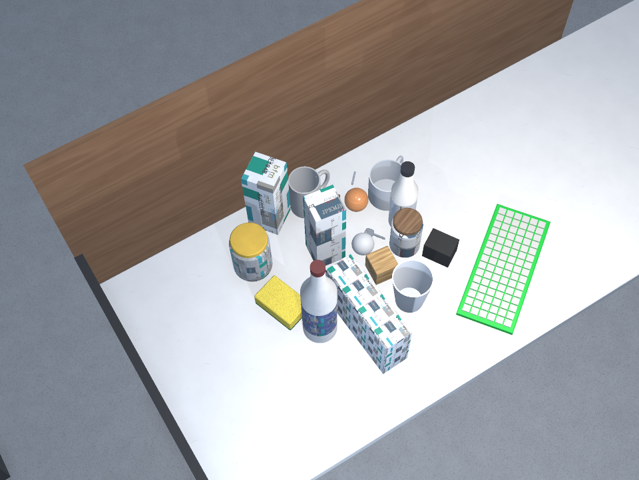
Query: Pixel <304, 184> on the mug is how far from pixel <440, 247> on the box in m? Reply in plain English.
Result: The 3D distance between pixel <440, 247> on the box and pixel <304, 184> on the mug comes to 0.36 meters.
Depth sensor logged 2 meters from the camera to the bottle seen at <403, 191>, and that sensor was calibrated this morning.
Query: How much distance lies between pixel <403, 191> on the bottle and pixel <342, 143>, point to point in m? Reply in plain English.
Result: A straight line from pixel <403, 191> on the bottle to pixel <342, 143> would be 0.8 meters long.
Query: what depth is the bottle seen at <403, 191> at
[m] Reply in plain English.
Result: The depth at the bottle seen at <403, 191> is 2 meters.
